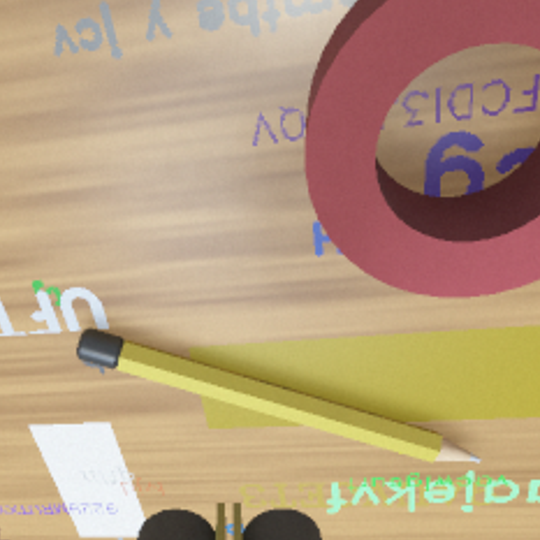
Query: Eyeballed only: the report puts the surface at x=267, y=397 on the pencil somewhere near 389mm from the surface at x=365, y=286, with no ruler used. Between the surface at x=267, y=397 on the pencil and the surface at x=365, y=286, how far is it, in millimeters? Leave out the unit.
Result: 35
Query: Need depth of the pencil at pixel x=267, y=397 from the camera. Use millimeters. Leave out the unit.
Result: 152
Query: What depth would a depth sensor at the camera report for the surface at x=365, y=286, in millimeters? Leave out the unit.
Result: 143
